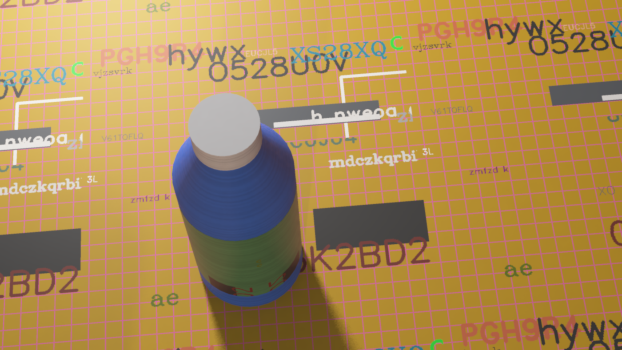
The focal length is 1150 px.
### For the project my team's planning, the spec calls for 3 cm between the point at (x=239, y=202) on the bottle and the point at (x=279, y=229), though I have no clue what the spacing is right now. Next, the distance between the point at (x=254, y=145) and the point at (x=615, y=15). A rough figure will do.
29 cm

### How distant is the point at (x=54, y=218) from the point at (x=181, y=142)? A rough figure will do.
8 cm

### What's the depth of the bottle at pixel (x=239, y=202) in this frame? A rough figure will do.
49 cm

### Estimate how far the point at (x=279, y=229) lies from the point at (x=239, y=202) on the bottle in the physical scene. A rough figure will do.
4 cm

